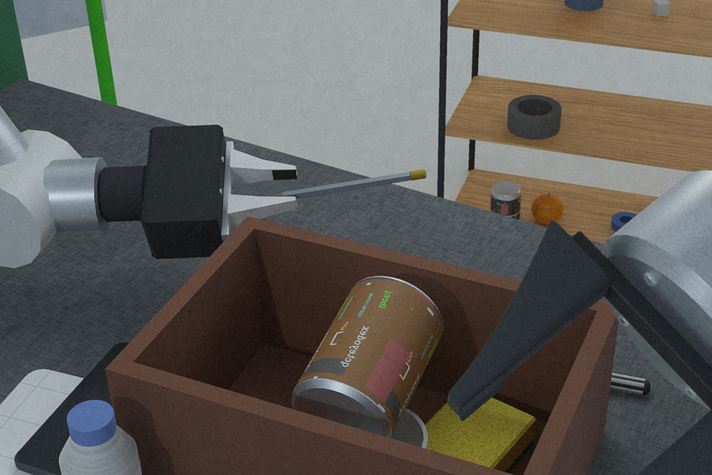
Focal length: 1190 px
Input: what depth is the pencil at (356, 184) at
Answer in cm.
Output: It's about 100.8cm away.
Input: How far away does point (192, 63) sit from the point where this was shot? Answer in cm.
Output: Estimated at 349.1cm.
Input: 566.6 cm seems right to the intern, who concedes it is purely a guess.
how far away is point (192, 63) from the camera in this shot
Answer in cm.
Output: Maybe 349.1cm.
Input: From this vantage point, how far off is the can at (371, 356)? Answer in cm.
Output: 79.8cm.
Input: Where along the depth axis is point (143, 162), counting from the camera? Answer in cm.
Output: Approximately 125.8cm.
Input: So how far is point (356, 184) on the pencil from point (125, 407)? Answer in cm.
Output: Approximately 30cm.
